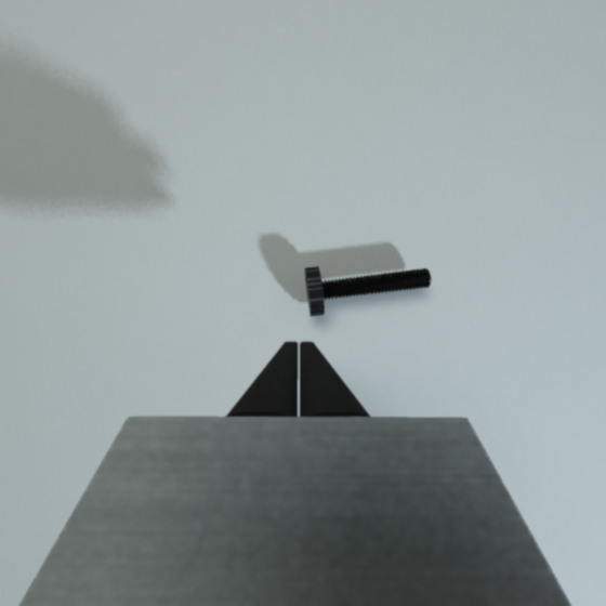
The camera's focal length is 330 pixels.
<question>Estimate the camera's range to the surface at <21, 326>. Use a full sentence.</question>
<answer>Seen from the camera, the surface at <21, 326> lies at a depth of 20.4 cm.</answer>
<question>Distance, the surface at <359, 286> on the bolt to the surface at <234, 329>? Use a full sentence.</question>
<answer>Between the surface at <359, 286> on the bolt and the surface at <234, 329>, the distance is 8.2 cm.</answer>
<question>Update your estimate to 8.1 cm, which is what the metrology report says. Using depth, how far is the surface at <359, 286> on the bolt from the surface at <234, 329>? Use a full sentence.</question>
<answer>The Euclidean distance from the surface at <359, 286> on the bolt to the surface at <234, 329> measures 8.1 cm.</answer>
